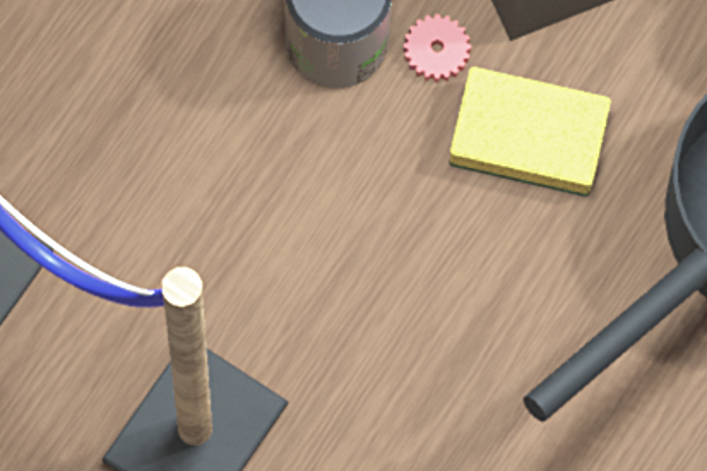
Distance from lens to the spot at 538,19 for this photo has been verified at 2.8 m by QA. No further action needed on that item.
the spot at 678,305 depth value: 2.7 m
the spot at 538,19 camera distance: 2.8 m
